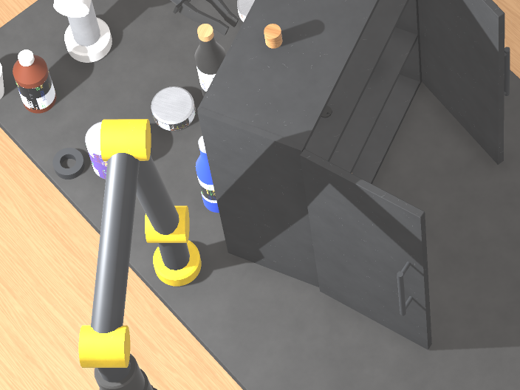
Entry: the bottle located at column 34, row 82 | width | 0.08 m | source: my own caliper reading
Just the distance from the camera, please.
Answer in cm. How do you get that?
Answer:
Physical size ≈ 8.0 cm (given)
Endpoints: (18, 86), (49, 76)
Apparent size = √((49 − 18)² + (86 − 76)²) = 33 px
Focal length ≈ 2410 px
Depth = focal length × physical size ÷ apparent size = 2410 × 8.0 ÷ 33 = 584.2 cm
